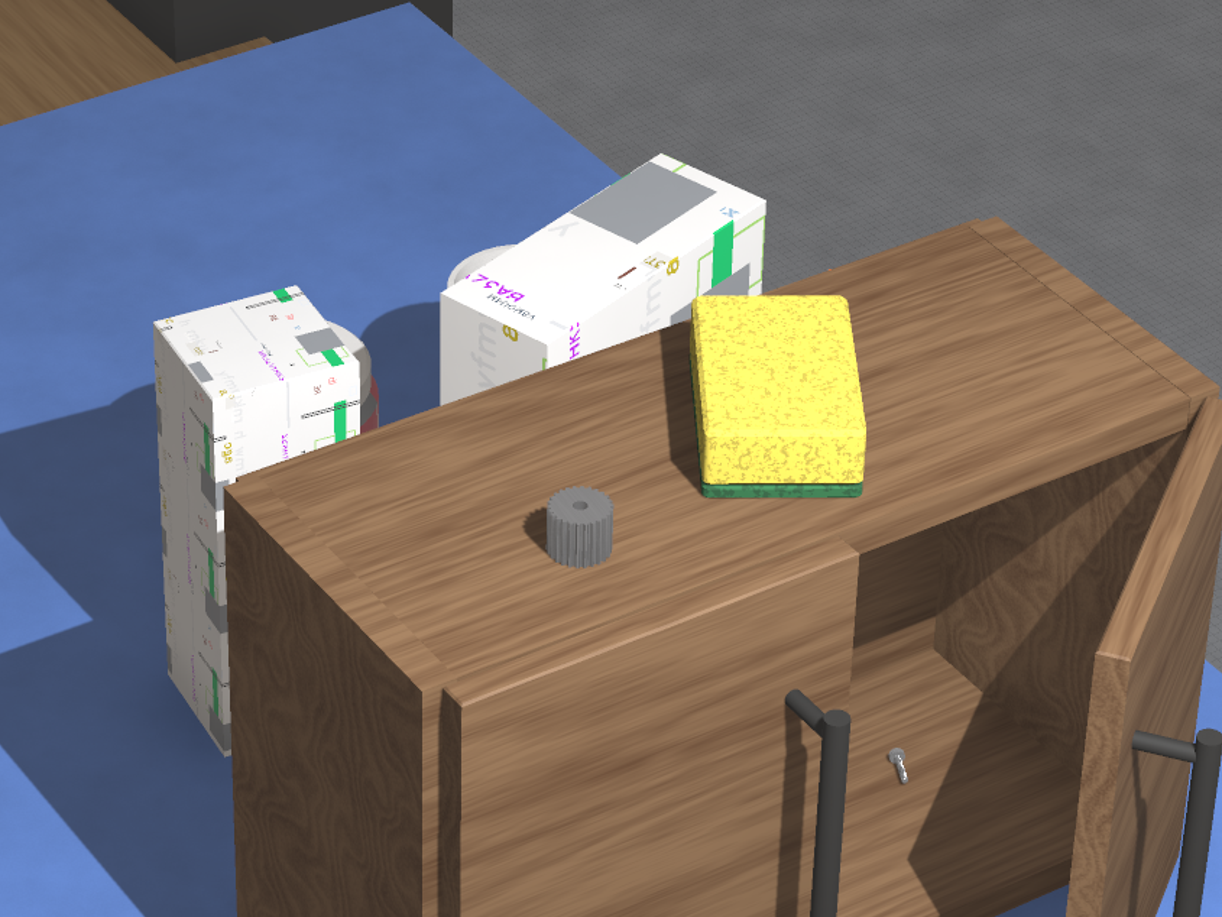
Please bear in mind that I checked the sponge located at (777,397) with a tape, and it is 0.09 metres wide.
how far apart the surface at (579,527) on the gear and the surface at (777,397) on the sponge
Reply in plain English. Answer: I get 0.14 metres.
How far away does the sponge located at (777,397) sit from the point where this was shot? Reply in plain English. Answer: 2.4 metres from the camera.
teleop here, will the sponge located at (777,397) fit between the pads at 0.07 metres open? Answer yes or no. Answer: no
